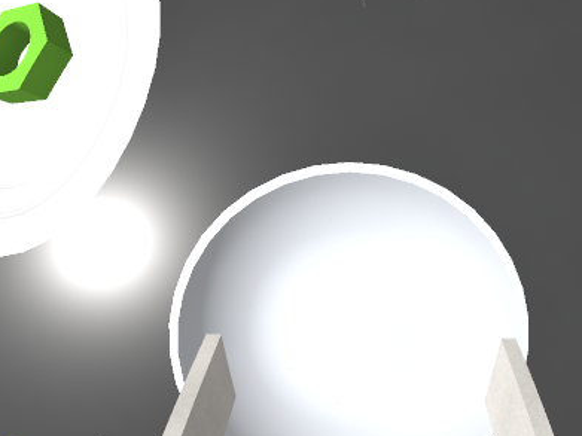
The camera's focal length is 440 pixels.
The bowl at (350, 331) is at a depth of 15.7 centimeters.
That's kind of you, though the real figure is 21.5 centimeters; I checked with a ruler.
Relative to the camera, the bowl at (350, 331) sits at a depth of 21.5 centimeters.
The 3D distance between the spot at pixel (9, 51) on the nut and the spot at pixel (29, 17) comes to 3.4 centimeters.
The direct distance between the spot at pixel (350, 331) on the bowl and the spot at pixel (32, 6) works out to 25.9 centimeters.
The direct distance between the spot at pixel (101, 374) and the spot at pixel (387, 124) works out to 21.8 centimeters.
